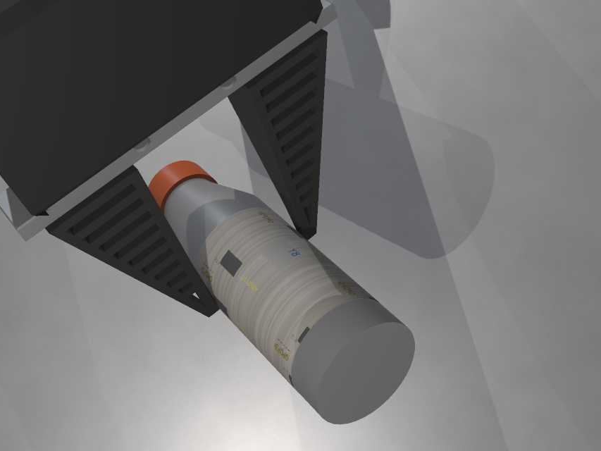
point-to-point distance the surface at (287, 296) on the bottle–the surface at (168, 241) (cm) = 4.6
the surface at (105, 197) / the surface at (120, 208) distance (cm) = 0.8
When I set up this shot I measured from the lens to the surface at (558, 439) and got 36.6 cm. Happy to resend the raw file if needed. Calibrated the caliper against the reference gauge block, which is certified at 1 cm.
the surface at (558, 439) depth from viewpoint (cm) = 36.6
